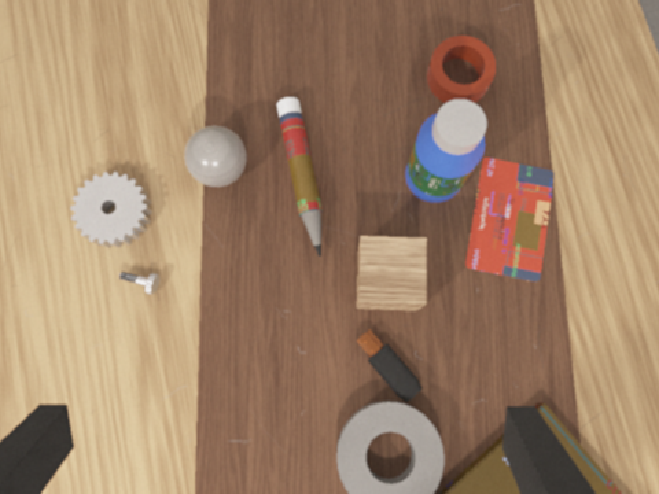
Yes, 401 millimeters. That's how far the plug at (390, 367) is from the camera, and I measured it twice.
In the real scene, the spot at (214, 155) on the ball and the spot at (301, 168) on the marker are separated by 64 millimeters, point to point.
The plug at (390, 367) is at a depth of 401 millimeters.
